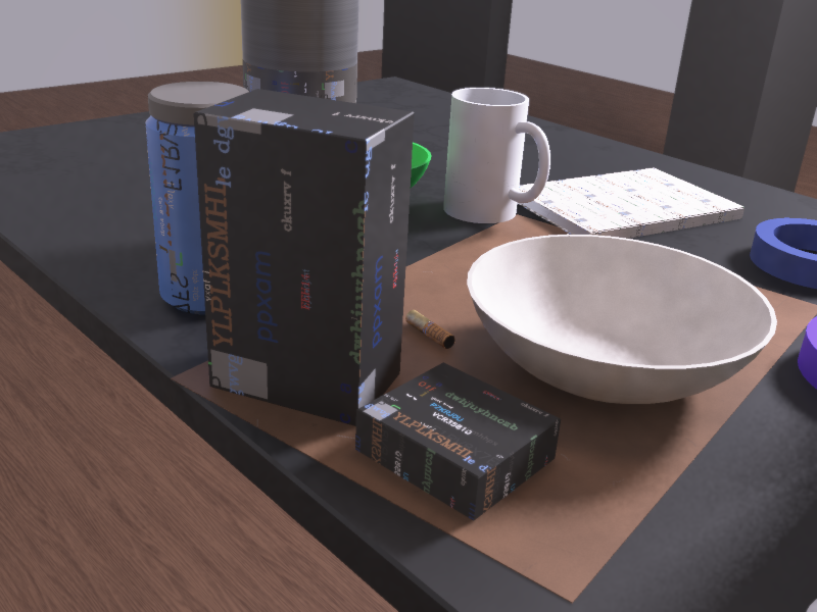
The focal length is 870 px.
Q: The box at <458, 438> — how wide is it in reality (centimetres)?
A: 8.9cm
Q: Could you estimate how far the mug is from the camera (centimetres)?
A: 77.9cm
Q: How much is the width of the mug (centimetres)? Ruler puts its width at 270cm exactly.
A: It looks closer to 9.5cm, so I'd double-check that 270cm.
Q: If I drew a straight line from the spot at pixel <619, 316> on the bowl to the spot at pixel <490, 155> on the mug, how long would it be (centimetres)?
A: 22.2cm
